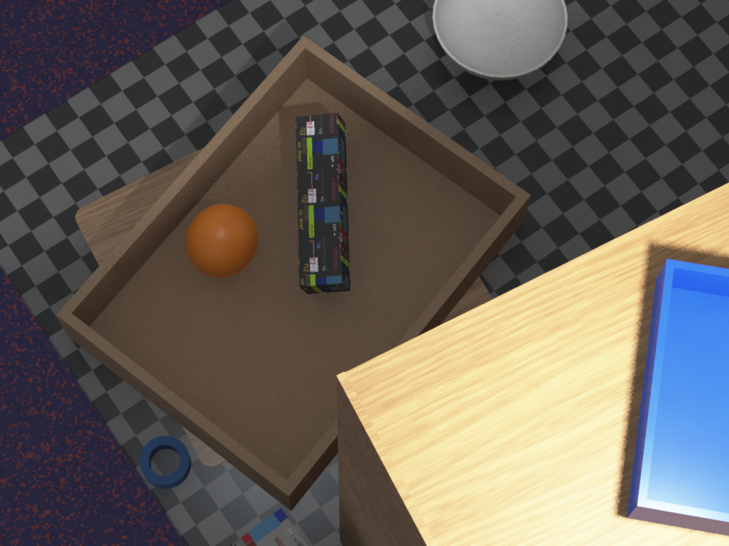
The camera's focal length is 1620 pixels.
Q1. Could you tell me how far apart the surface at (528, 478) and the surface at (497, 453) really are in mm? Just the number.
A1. 25

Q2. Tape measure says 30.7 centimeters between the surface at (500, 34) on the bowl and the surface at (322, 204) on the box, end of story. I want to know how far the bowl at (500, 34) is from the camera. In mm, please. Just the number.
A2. 1815

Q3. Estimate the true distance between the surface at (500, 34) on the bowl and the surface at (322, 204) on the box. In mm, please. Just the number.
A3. 307

